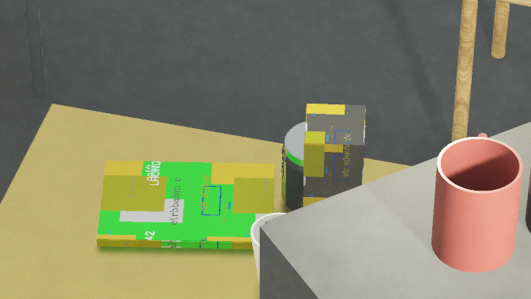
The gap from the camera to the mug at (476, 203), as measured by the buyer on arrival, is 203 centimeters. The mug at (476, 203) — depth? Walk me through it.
Distance from the camera ≈ 203.0 cm (as stated)
There's nothing to calculate: the depth is 203.0 cm.
